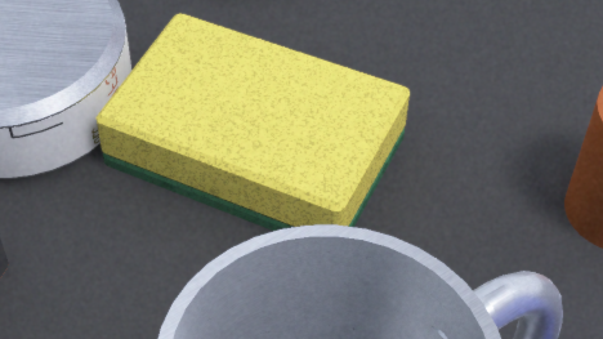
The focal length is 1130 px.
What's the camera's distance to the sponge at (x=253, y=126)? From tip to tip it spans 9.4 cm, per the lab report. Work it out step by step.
True size ≈ 9.4 cm (given)
Opposite edges: (120, 86), (383, 173)
Apparent size = √((383 - 120)² + (173 - 86)²) = 277 px
Depth = focal length · true size / apparent size = 1130 · 9.4 / 277 = 38.3 cm
